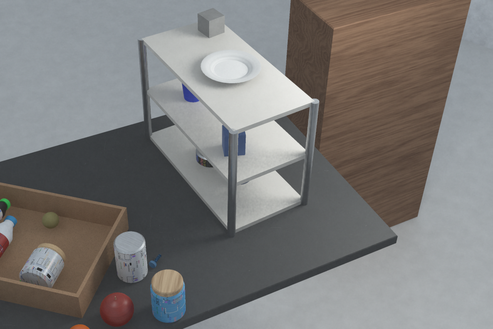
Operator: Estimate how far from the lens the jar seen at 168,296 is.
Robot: about 5.4 feet
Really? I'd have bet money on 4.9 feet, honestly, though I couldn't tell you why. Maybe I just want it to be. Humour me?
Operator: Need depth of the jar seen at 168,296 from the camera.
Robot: about 5.4 feet
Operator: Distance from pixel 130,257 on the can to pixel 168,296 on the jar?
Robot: about 0.5 feet
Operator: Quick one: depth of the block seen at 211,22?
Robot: about 6.5 feet
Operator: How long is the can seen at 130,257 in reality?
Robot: about 0.4 feet
